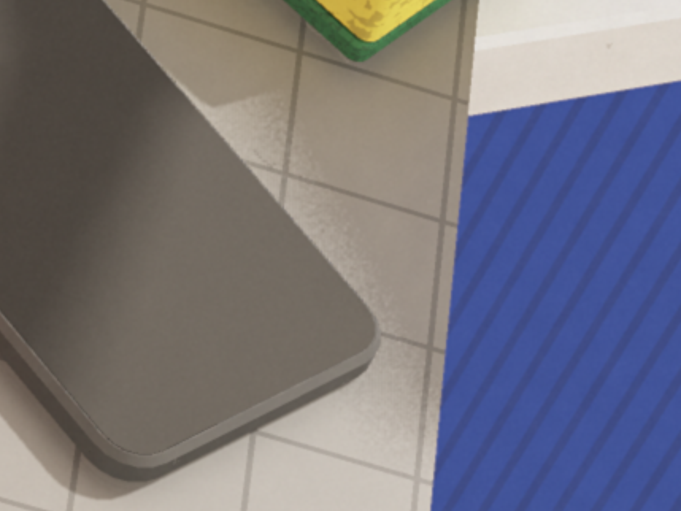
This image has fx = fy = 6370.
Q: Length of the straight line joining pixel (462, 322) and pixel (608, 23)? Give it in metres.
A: 0.62 metres.
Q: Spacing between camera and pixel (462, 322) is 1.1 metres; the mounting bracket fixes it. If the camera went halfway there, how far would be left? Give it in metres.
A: 0.55 metres.
